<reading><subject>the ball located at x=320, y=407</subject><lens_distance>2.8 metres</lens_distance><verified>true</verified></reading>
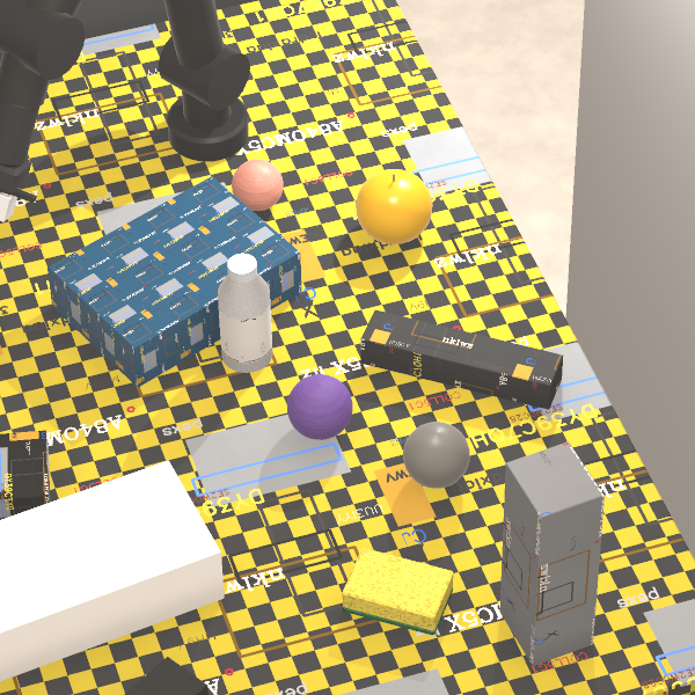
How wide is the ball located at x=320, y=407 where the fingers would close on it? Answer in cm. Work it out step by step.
Distance from the camera: about 280.0 cm, as given
Endpoints: (287, 407), (351, 407)
Span in the image = 351 - 287 = 64 px
Focal length: about 2870 px
True span = distance from the camera * span in the image / focal length = 280.0 * 64 / 2870 = 6.2 cm
